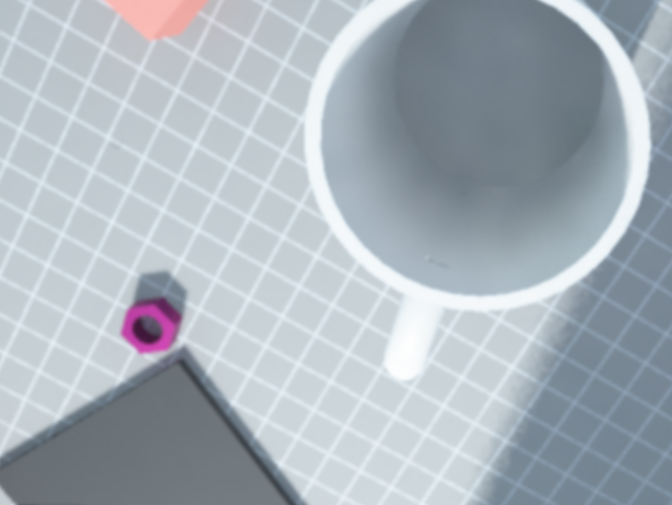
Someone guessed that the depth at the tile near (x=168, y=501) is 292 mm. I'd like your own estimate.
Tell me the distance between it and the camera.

354 mm.

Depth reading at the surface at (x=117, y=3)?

284 mm.

